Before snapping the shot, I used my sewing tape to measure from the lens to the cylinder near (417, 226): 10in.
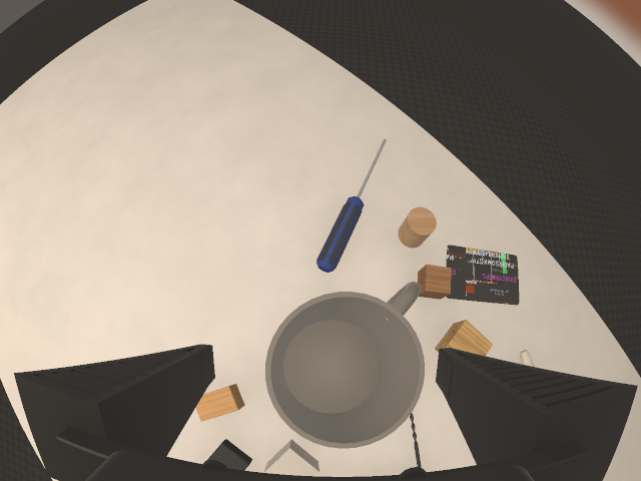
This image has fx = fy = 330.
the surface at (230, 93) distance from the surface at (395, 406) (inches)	13.3
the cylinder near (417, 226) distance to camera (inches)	10
